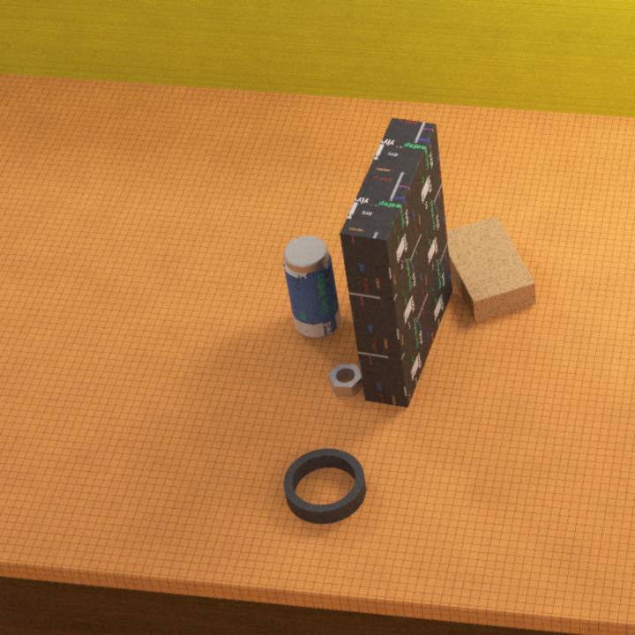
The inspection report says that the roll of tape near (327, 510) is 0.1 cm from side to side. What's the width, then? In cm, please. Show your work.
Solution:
0.1 cm can't be right, so I'll go by the picture.
Distance: about 230.4 cm
Edge pixels: (285, 492), (364, 479)
Apparent size = sqrt((364 - 285)^2 + (492 - 479)^2) = 80 px
Focal length: about 1910 px
True size = distance * apparent size / focal length = 230.4 * 80 / 1910 = 9.7 cm
